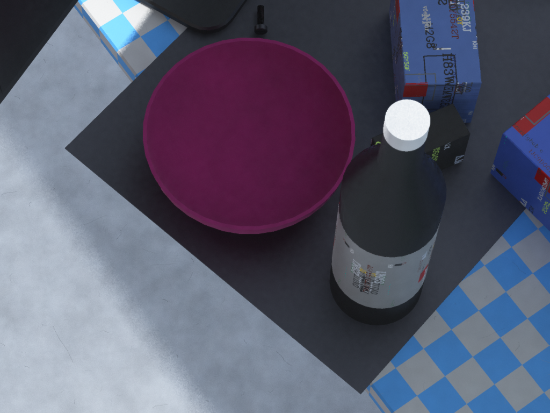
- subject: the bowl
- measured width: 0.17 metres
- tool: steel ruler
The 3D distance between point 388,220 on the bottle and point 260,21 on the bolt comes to 0.34 metres.
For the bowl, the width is 0.17 metres.
